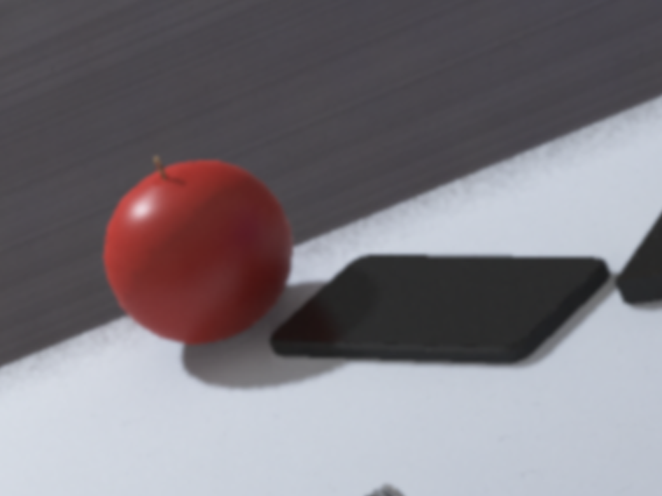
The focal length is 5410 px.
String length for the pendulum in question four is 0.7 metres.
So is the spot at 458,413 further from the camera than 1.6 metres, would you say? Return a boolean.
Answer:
true
